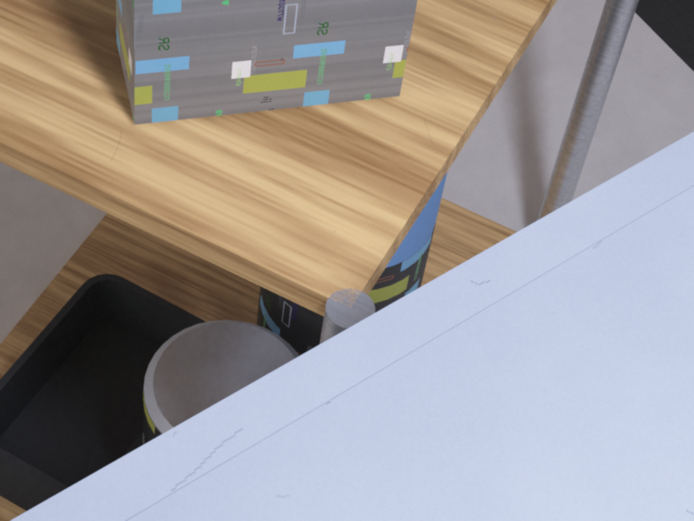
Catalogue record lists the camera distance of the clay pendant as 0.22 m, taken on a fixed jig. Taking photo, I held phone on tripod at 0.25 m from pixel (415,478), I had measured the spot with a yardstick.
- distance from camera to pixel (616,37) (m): 0.67
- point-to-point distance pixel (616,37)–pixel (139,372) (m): 0.26
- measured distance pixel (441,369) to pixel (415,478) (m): 0.02
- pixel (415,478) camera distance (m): 0.25
